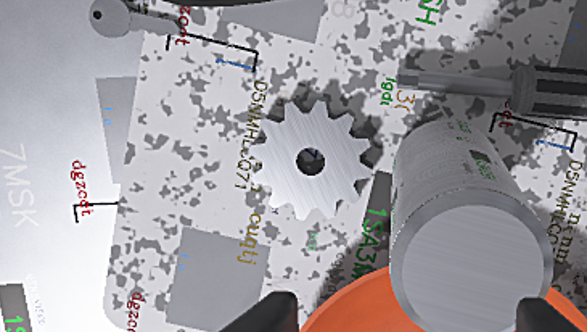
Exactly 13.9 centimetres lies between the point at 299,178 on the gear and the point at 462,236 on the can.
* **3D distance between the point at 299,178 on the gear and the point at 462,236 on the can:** 13.9 centimetres
